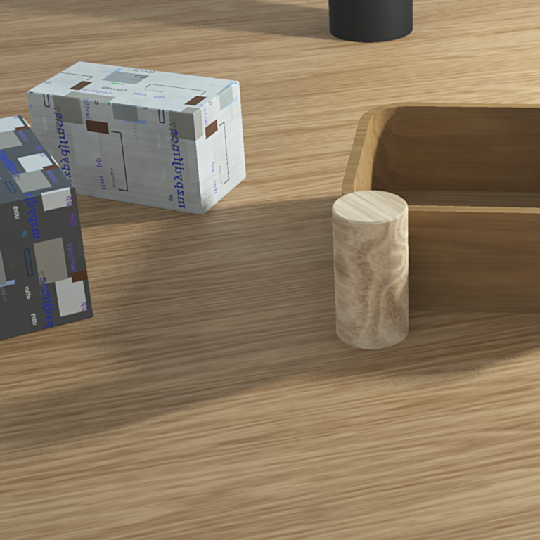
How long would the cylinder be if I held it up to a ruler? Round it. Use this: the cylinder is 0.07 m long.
0.07 m

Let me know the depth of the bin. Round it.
0.71 m

